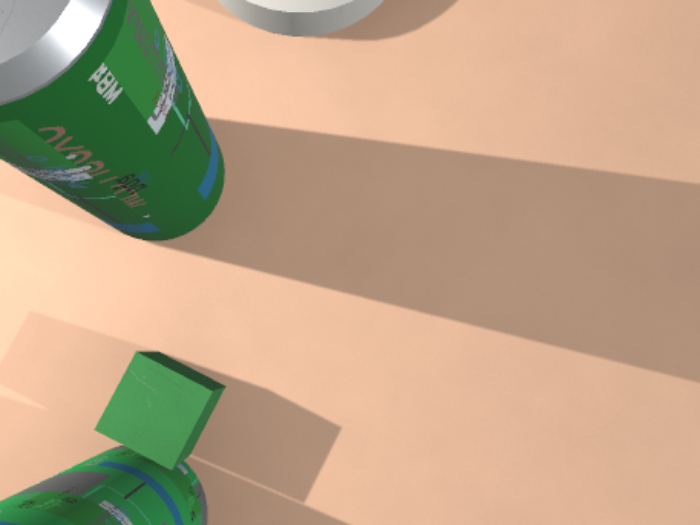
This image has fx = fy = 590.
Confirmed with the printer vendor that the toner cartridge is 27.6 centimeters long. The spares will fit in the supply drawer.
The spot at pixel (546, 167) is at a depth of 24.3 centimeters.
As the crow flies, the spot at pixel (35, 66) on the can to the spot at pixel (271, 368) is 14.6 centimeters.
